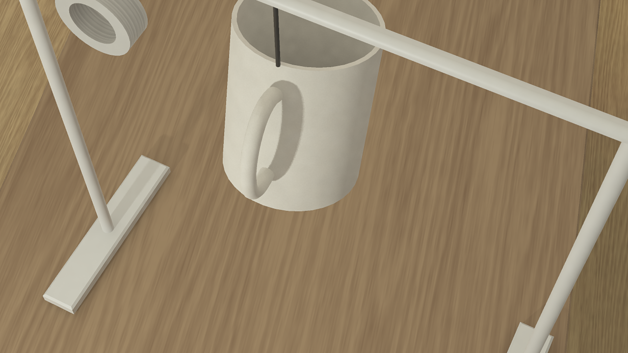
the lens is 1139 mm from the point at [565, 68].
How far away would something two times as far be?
It works out to 2278 mm.
